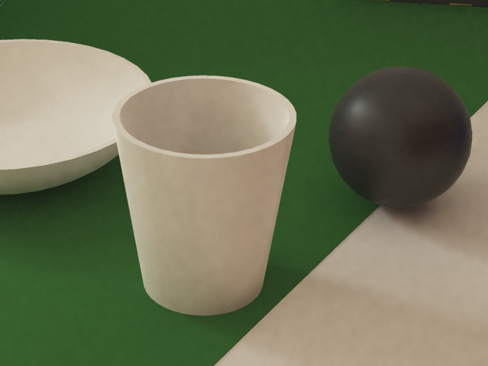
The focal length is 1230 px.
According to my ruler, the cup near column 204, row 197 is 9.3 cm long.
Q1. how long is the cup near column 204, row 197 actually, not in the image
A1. 9.3 cm

